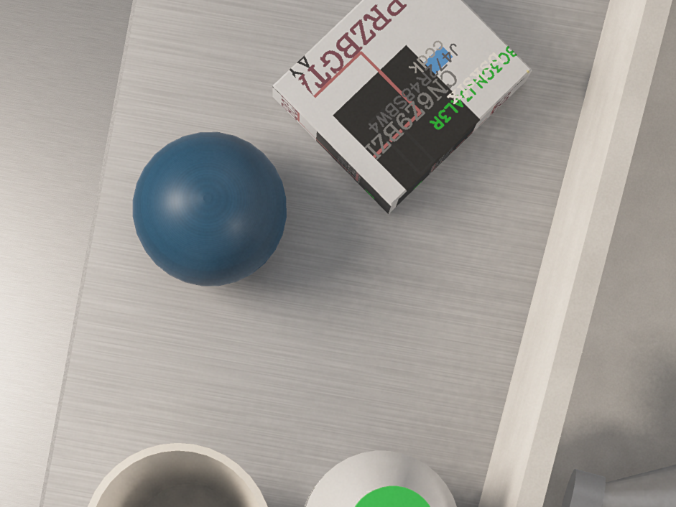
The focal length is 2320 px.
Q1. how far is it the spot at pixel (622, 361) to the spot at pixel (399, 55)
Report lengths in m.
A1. Looks like 0.168 m.

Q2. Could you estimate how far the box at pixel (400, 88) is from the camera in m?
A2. The depth is 1.016 m.

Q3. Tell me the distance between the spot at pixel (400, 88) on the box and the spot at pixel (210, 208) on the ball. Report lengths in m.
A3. roughly 0.108 m

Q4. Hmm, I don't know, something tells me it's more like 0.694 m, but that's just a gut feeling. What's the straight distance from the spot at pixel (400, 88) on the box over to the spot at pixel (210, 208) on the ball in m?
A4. roughly 0.108 m

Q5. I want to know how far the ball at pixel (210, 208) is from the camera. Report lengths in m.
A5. It's about 0.969 m away.

